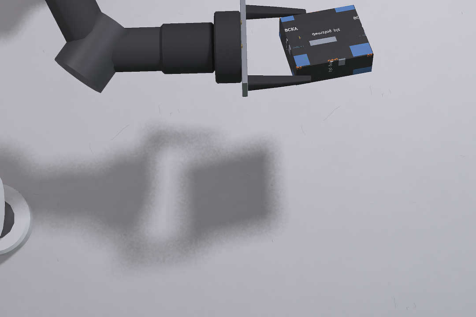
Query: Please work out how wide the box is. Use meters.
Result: 0.086 m
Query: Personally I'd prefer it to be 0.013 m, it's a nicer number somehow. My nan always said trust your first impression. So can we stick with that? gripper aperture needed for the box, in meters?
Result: 0.086 m
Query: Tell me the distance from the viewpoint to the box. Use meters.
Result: 1.116 m
